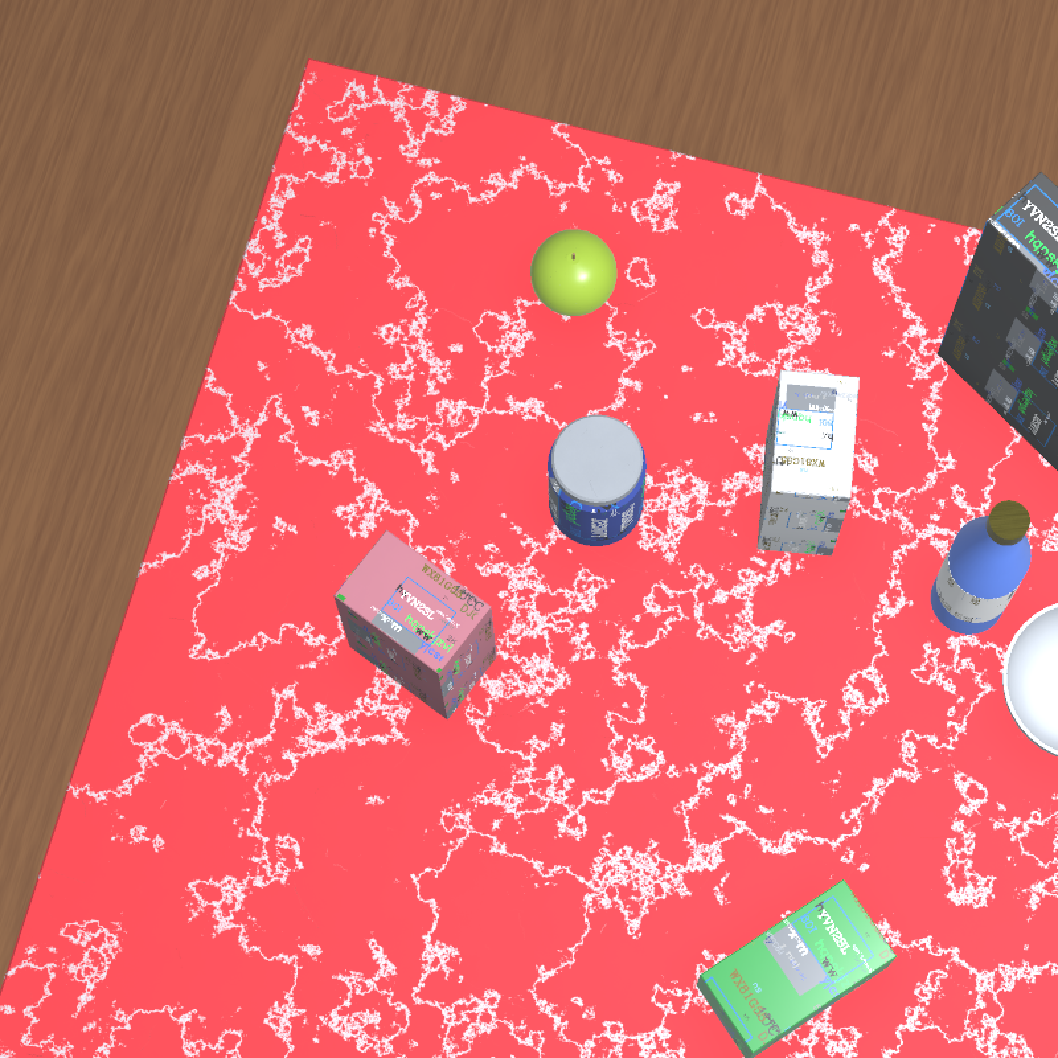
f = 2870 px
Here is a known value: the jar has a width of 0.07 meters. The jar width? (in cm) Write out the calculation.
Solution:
Real size = 7.0 cm (your figure)
No estimate is needed, so the answer is 7.0 cm.
